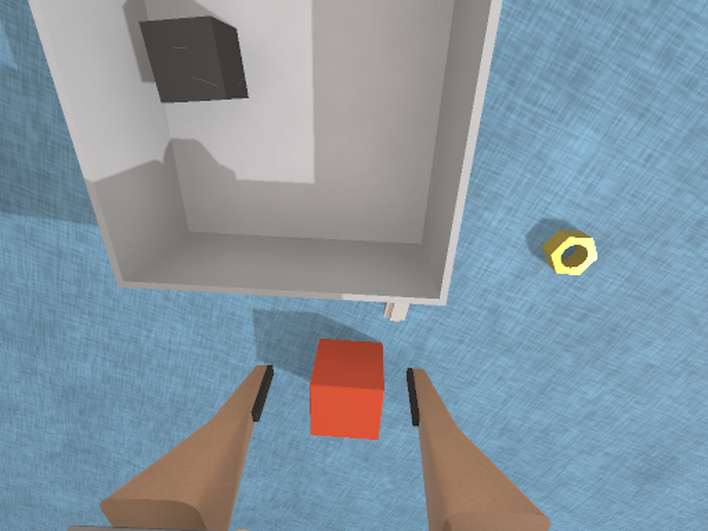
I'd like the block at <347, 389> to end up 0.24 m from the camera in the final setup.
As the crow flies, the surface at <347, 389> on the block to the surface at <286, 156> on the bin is 0.117 m.
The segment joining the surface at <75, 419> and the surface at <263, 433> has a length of 0.139 m.
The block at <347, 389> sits 0.174 m from the camera.
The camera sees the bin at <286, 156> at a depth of 0.158 m.
